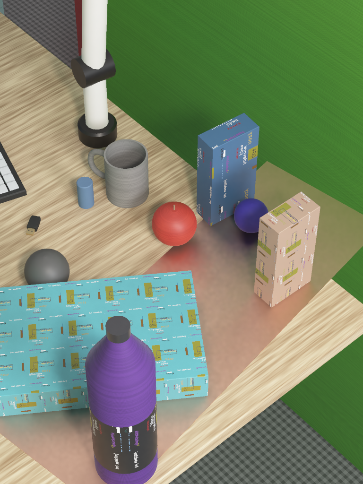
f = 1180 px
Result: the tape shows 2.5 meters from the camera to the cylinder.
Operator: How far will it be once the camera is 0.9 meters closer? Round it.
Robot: 1.6 meters
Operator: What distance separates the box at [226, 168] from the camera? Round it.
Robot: 2.4 meters
